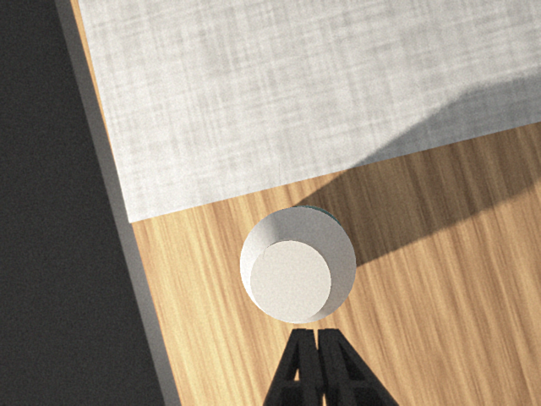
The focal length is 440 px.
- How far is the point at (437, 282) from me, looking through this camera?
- about 0.285 meters
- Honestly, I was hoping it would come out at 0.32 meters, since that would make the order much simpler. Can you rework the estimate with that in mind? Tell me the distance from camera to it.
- about 0.285 meters
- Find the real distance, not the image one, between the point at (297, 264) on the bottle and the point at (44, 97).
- about 0.845 meters
